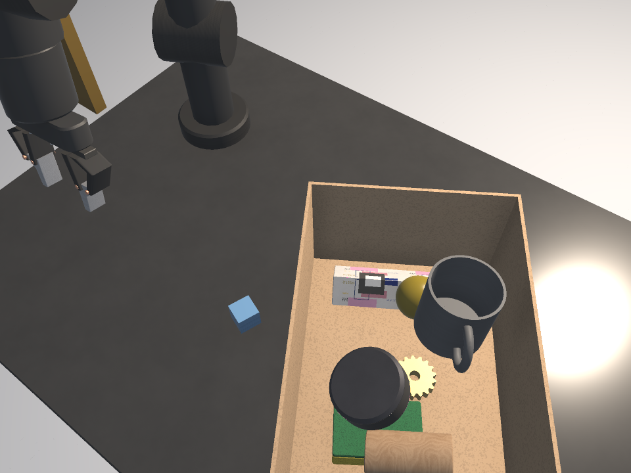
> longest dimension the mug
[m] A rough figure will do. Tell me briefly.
Roughly 0.12 m at its longest.
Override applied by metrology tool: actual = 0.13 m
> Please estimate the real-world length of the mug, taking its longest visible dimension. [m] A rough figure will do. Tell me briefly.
0.13 m end to end.
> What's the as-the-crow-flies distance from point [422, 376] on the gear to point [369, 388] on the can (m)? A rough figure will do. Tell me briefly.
0.16 m
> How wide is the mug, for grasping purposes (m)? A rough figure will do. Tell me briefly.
0.09 m
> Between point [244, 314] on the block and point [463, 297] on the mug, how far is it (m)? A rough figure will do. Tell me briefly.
It comes to 0.32 m.
